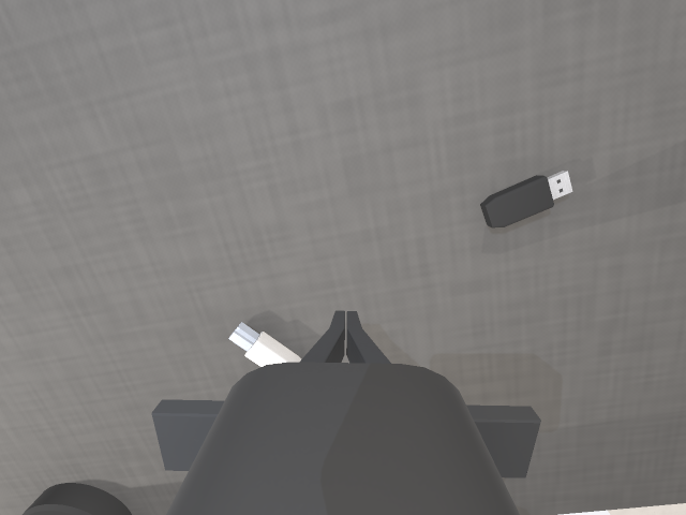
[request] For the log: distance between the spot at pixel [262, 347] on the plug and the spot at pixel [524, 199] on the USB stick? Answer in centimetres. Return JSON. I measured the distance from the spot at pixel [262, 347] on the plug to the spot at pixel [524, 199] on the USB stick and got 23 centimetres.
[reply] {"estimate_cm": 23}
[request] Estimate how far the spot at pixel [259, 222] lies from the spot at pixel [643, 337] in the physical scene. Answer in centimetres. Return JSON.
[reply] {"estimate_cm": 33.4}
